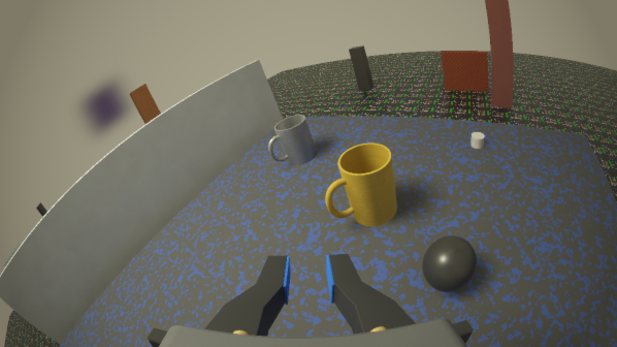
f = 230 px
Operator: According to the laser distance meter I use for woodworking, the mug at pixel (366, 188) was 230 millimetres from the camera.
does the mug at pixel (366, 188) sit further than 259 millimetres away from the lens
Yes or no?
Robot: no
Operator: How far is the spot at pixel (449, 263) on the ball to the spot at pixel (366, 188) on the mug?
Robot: 110 millimetres
